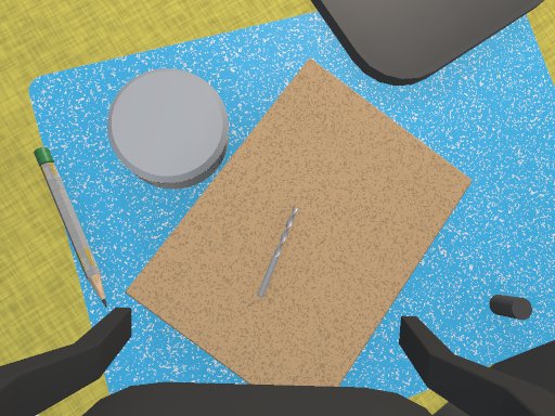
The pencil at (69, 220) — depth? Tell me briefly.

I'd say 29.3 centimetres.

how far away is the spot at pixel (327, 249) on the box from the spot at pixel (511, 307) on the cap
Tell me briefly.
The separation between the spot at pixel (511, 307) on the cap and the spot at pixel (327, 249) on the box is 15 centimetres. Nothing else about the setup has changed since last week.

According to the information above, 15 centimetres.

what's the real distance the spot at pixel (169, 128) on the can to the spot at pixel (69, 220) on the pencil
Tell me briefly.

Straight line: 9.6 centimetres.

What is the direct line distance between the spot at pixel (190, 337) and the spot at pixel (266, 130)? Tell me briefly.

13.7 centimetres

